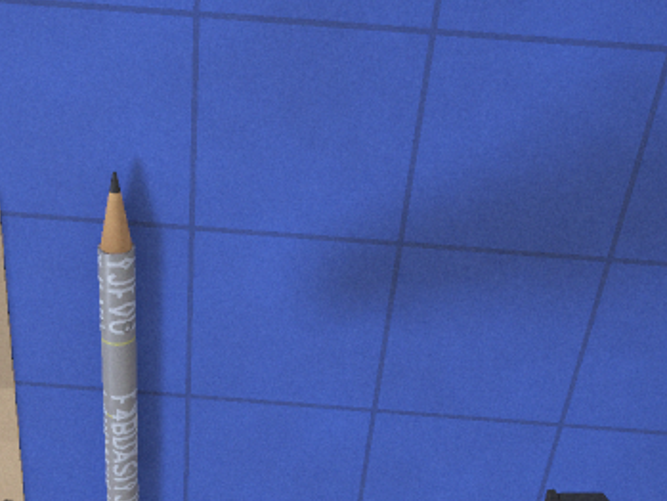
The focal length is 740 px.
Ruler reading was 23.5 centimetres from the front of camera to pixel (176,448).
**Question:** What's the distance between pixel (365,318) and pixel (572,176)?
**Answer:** 6.7 centimetres

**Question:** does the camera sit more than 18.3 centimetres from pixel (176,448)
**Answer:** yes

